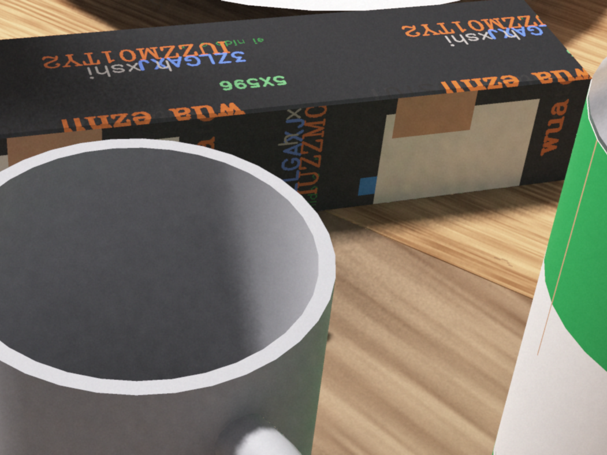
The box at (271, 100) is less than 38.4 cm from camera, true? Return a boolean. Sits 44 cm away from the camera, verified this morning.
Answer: False
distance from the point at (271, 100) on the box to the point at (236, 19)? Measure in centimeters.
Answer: 14.5 cm.
